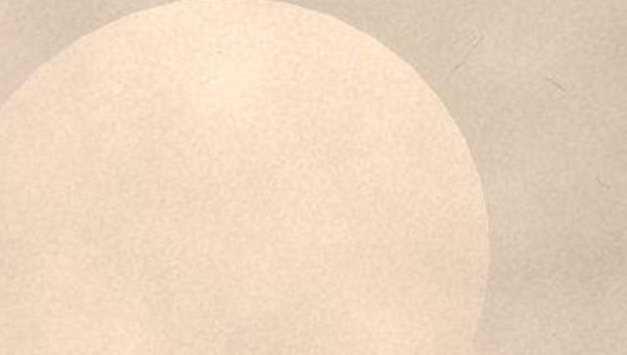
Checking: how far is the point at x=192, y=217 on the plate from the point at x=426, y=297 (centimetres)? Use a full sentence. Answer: The point at x=192, y=217 on the plate and the point at x=426, y=297 are 4 cm apart.
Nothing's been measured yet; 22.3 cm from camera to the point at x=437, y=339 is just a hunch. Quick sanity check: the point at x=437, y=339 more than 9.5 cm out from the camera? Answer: yes
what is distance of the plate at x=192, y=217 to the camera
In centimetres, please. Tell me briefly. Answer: The depth at the plate at x=192, y=217 is 13.6 cm.
